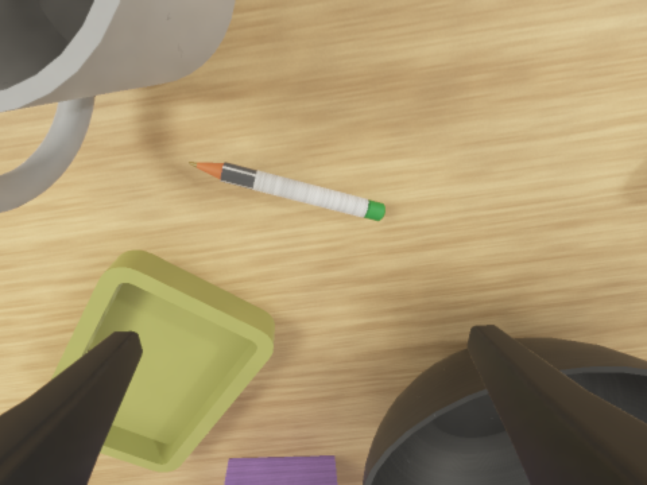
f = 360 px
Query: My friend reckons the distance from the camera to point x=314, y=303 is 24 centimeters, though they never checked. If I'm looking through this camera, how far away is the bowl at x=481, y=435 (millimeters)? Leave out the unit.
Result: 240
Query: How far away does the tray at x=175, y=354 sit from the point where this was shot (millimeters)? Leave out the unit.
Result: 193
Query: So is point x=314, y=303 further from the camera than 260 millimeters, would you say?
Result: No
